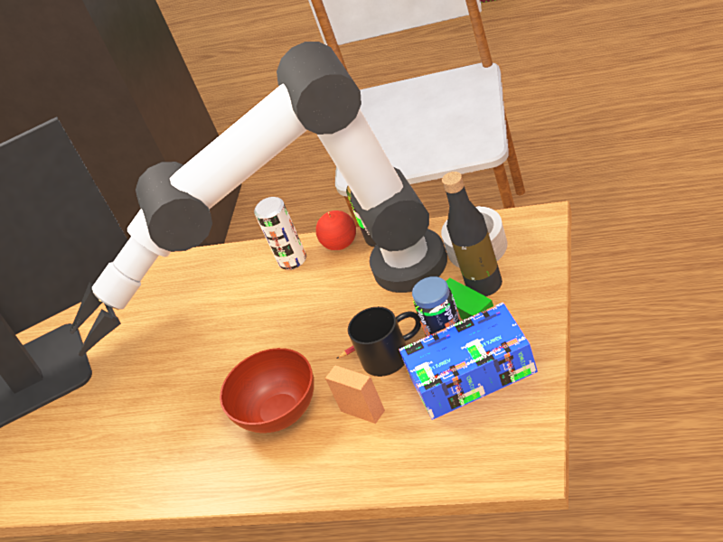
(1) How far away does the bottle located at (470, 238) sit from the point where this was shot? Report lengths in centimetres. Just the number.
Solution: 183
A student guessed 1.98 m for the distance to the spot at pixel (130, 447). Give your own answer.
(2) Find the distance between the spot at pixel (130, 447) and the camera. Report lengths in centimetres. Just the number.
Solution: 190
